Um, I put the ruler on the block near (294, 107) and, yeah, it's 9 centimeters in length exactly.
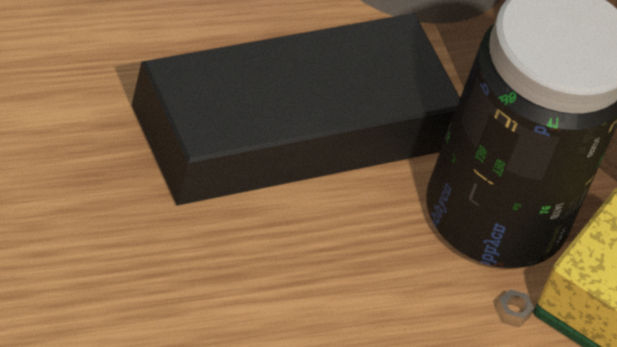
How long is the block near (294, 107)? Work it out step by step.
True span: about 9.0 cm (from the question)
There's nothing to calculate: the length is 9.0 cm.
